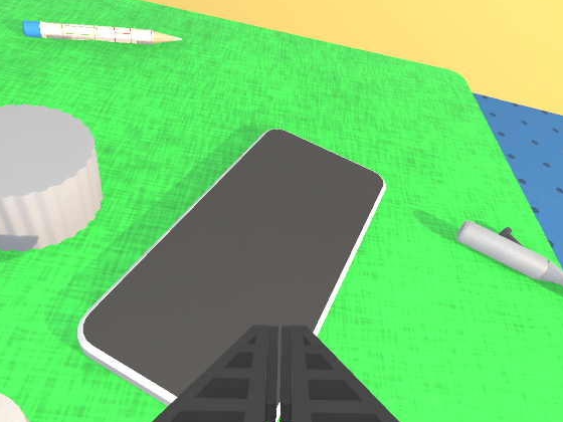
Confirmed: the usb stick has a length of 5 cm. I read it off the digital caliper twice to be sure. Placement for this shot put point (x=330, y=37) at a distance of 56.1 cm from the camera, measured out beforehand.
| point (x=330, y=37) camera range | 56.1 cm |
